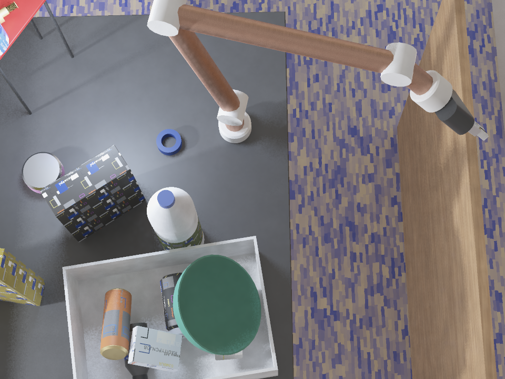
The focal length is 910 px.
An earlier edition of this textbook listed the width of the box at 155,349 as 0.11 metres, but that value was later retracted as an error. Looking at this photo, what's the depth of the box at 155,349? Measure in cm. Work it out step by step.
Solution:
Real size ≈ 9.8 cm
Edges: (130, 344), (180, 353)
Size in the image = √((180 - 130)² + (353 - 344)²) = 51 px
Distance = focal length × real size / size in the image = 910 × 9.8 / 51 = 174.9 cm
